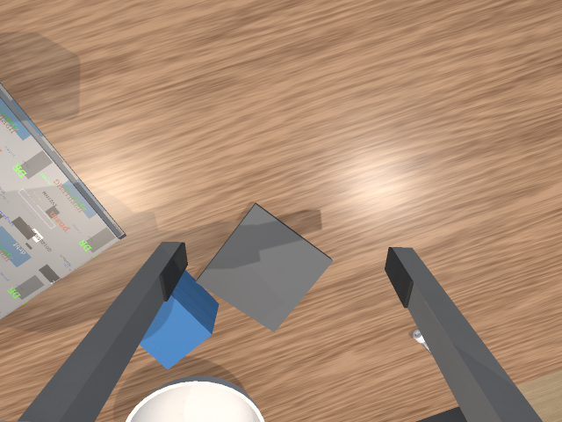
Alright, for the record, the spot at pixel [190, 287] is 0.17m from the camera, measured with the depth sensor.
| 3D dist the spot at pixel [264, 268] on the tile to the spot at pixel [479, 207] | 0.148m |
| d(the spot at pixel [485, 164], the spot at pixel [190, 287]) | 0.201m |
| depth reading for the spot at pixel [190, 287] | 0.17m |
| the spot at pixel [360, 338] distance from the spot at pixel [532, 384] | 1.125m |
